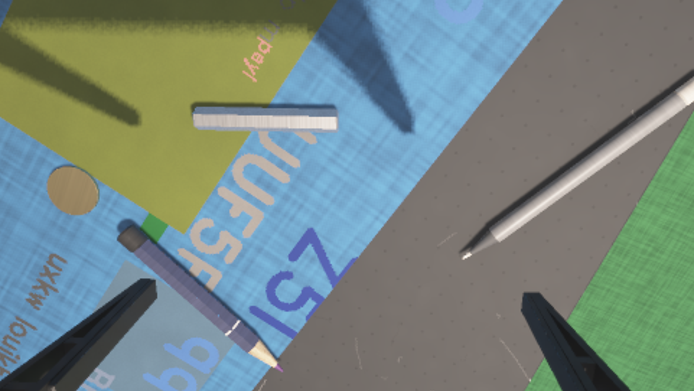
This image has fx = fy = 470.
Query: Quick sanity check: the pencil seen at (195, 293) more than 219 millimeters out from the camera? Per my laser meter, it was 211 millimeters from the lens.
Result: no
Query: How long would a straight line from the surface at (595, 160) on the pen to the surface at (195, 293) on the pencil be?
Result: approx. 175 millimeters
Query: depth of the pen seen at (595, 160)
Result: approx. 180 millimeters
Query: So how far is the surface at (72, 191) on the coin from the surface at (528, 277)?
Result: approx. 201 millimeters
